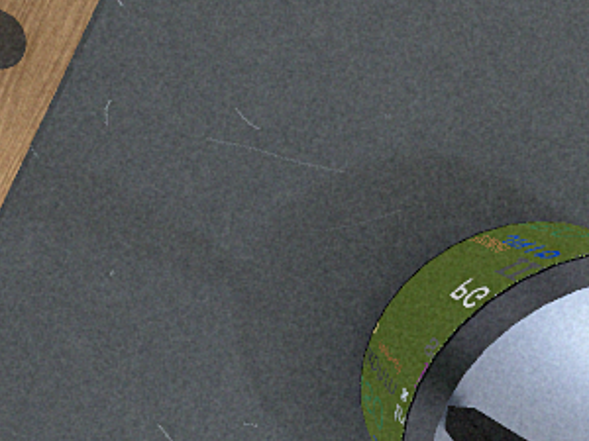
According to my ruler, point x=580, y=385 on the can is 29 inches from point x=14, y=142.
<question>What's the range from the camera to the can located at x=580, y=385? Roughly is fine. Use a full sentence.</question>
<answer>Relative to the camera, the can located at x=580, y=385 sits at a depth of 4 inches.</answer>
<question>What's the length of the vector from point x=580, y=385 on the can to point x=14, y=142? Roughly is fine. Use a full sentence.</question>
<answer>The straight-line distance between point x=580, y=385 on the can and point x=14, y=142 is 29 inches.</answer>
